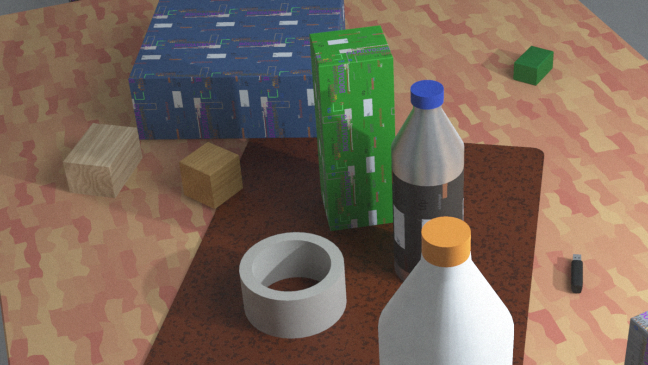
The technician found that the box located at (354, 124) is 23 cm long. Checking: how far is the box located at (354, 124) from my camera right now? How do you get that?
Actual span = 23.0 cm (your figure)
Endpoints: (349, 29), (364, 226)
Apparent span = √((364 - 349)² + (226 - 29)²) = 198 px
Focal length ≈ 1130 px
Distance = focal length × actual span / apparent span = 1130 × 23.0 / 198 = 131.3 cm
